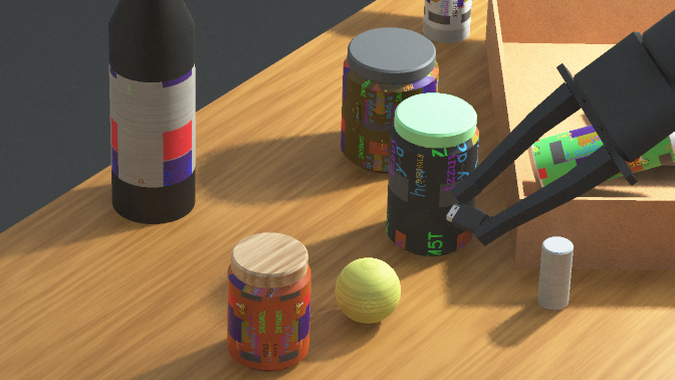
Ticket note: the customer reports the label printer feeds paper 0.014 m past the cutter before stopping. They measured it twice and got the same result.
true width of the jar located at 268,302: 0.07 m
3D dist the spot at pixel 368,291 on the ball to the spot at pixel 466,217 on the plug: 0.32 m
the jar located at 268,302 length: 0.12 m
